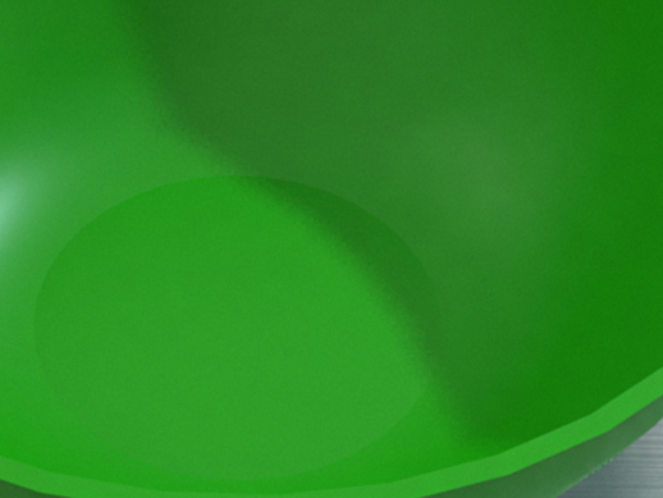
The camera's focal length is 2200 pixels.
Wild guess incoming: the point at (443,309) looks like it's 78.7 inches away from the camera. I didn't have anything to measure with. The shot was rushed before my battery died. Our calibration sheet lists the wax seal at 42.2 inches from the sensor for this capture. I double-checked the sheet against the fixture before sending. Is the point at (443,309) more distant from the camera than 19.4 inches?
No.
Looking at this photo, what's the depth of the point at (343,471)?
12.3 inches.
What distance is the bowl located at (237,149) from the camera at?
14.1 inches.
